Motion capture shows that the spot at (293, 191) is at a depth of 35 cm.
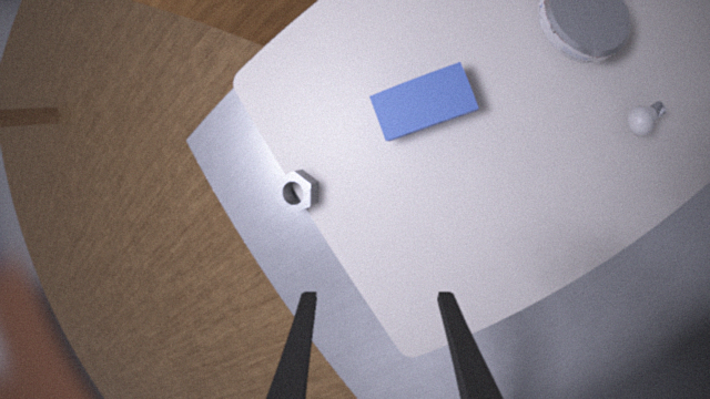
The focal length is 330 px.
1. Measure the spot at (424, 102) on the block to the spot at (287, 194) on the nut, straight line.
16.4 cm
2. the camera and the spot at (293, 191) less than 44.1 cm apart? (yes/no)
yes
